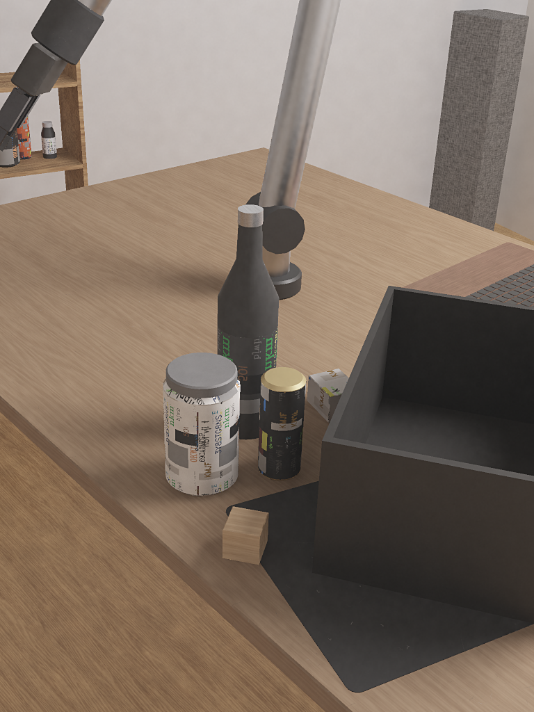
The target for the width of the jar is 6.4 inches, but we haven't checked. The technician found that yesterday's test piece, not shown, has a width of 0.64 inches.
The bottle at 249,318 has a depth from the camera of 42.6 inches.
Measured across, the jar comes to 3.4 inches.
